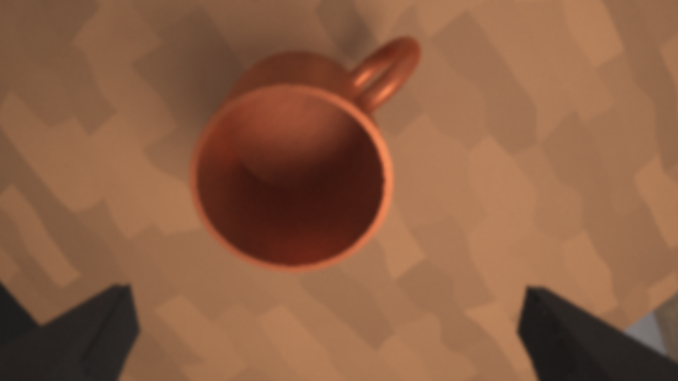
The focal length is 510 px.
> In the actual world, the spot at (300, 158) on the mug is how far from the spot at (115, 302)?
A straight line from the spot at (300, 158) on the mug to the spot at (115, 302) would be 17.8 cm long.
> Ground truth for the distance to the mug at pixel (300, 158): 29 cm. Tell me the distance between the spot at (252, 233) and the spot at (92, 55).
The spot at (252, 233) and the spot at (92, 55) are 14.1 cm apart.
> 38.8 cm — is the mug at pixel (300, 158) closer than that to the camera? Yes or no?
yes
